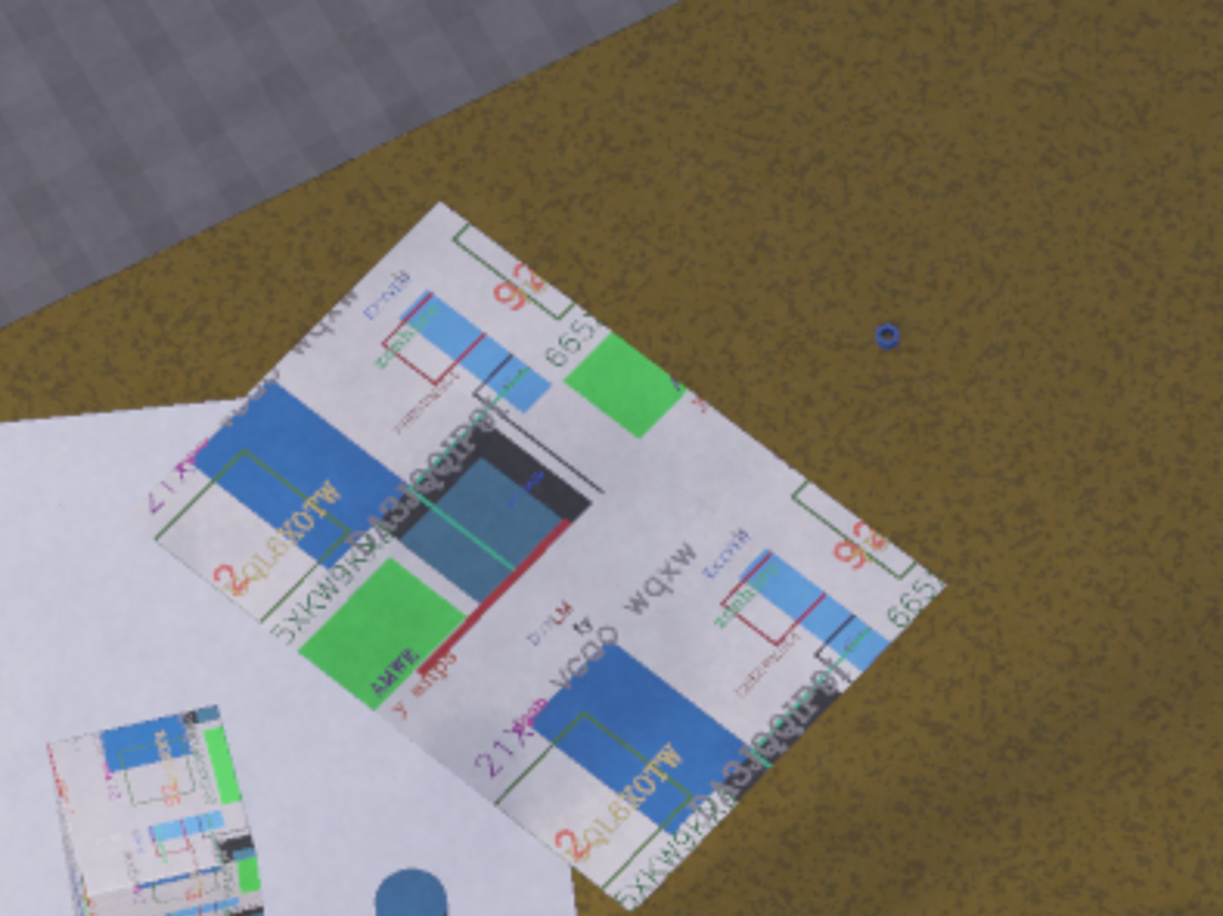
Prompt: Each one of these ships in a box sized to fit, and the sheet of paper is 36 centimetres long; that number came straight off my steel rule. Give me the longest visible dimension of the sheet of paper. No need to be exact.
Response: 36 centimetres

